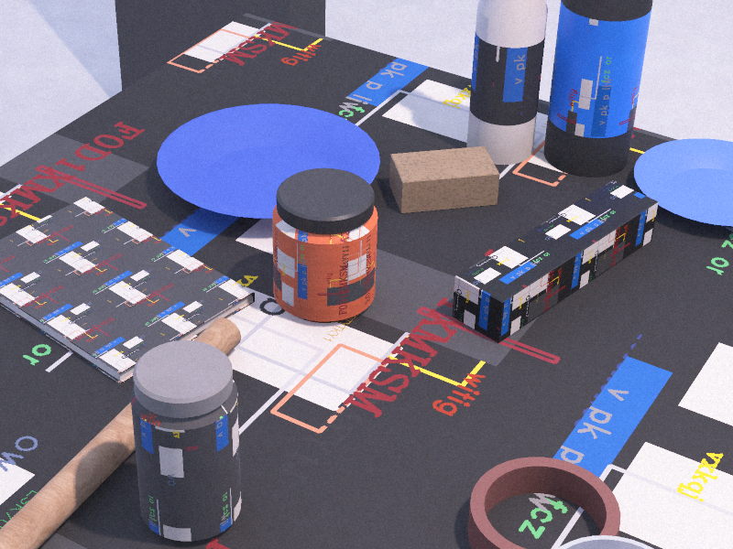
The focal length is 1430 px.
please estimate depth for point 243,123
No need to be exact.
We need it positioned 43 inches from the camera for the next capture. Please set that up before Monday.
51 inches
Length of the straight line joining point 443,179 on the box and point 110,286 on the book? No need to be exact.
12 inches
